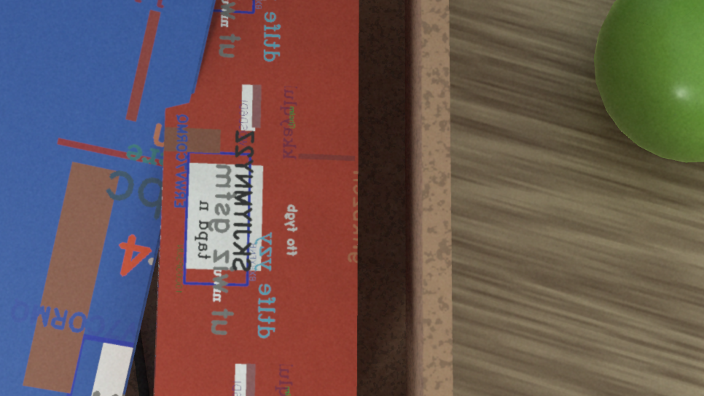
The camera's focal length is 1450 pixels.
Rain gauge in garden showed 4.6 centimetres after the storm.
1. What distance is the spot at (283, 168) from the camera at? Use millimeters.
Looks like 451 mm.
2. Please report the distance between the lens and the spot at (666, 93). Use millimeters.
That's 553 mm.
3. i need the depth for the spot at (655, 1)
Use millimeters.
Maybe 559 mm.
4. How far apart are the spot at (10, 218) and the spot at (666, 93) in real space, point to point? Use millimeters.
They're about 254 mm apart.
